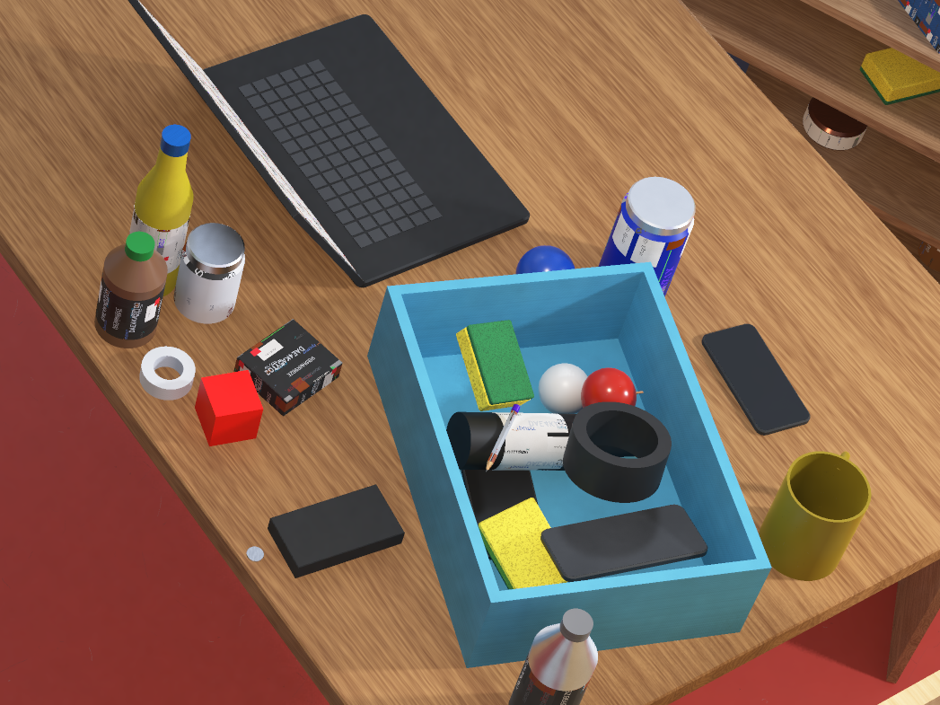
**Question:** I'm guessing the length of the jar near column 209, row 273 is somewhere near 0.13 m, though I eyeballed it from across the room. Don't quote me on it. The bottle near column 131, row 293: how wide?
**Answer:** about 0.07 m

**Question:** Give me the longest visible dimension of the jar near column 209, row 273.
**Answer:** about 0.11 m

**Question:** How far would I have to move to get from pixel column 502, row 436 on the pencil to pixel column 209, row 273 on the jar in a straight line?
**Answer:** about 0.36 m

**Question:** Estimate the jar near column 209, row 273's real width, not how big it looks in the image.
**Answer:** about 0.06 m

